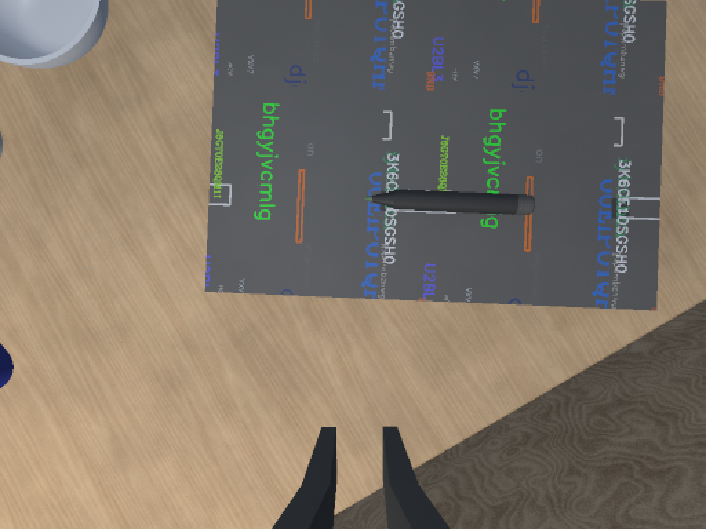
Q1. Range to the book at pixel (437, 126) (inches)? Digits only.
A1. 8.3

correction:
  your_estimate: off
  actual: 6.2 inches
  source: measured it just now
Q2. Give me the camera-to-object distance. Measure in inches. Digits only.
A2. 6.2

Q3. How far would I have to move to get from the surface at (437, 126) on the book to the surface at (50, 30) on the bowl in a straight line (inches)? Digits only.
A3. 7.2

